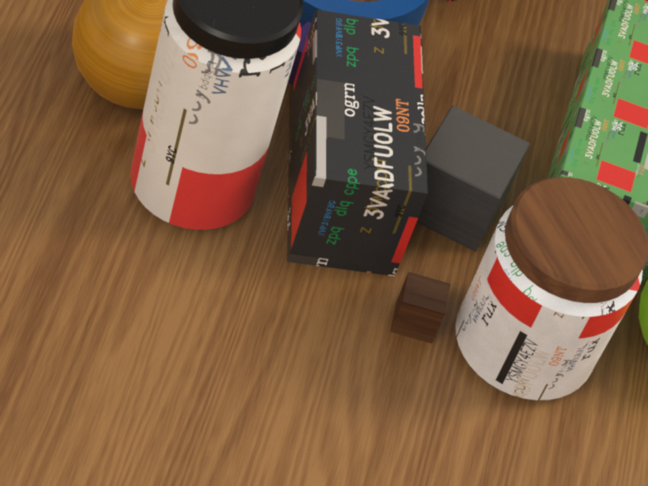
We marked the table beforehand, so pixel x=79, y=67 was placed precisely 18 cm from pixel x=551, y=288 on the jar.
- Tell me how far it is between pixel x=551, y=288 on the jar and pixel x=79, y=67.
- 18 cm
